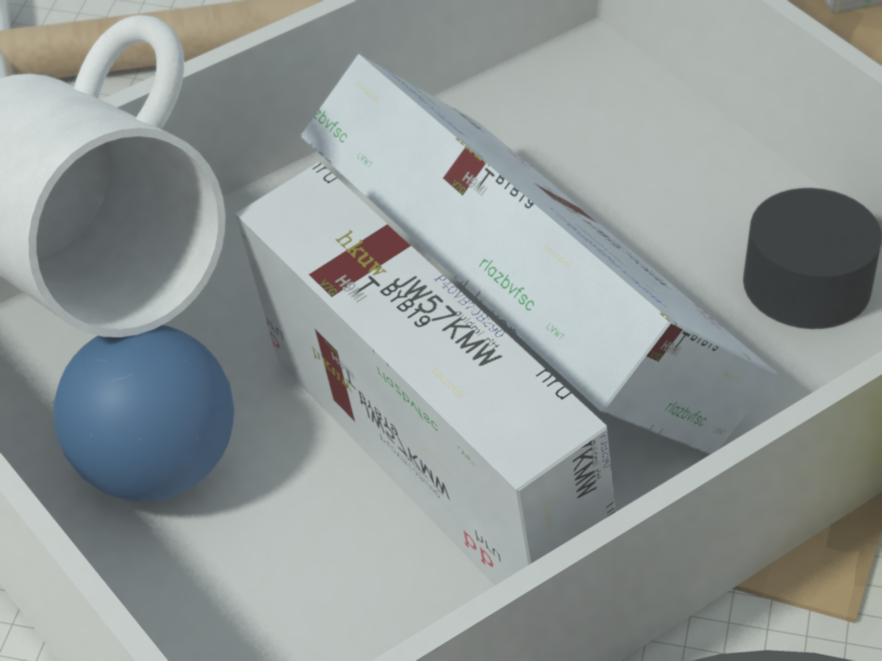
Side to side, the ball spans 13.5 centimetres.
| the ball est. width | 13.5 centimetres. |
